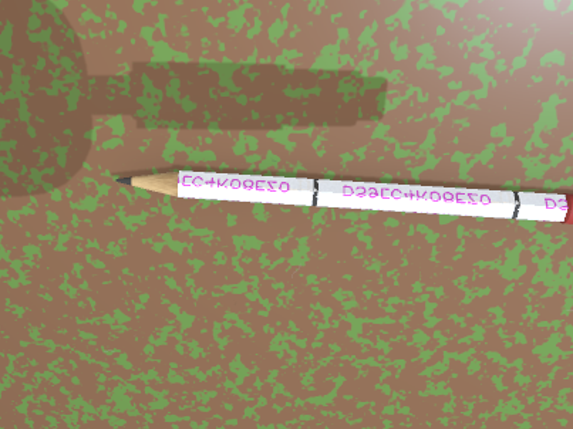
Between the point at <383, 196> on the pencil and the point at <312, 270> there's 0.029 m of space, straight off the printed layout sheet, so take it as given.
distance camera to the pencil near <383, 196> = 0.15 m
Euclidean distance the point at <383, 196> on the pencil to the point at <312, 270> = 0.029 m
